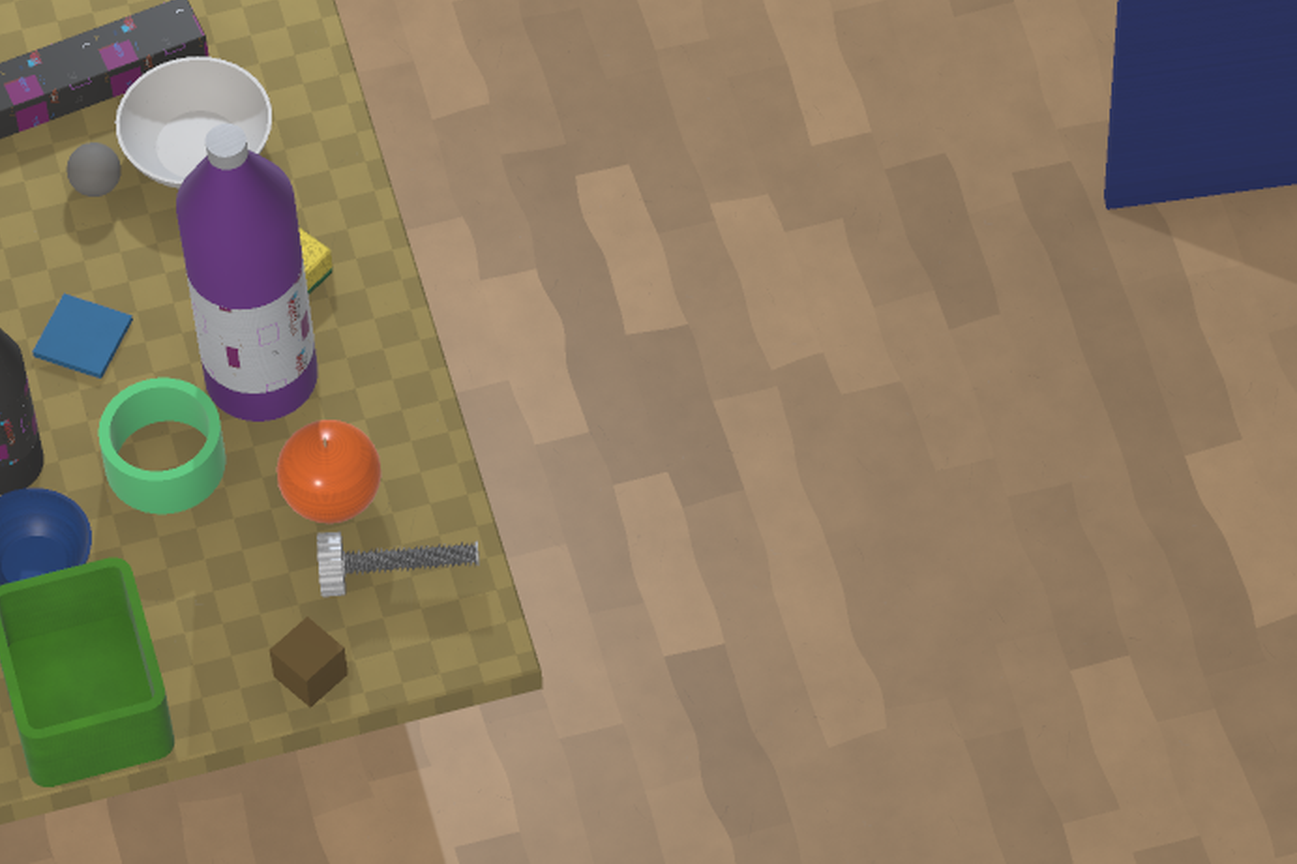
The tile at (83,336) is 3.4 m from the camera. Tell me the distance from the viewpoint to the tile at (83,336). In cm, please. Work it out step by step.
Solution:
Depth = 340.0 cm (as stated)
No estimate is needed, so the answer is 340.0 cm.
